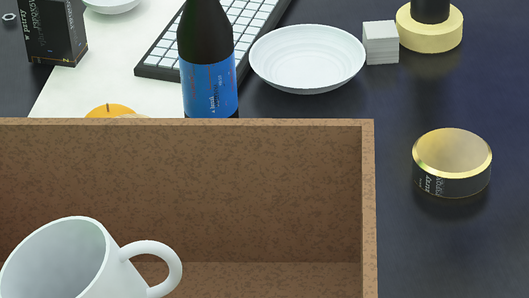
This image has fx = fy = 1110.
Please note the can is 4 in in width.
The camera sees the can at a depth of 56 in.
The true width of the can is 4 in.
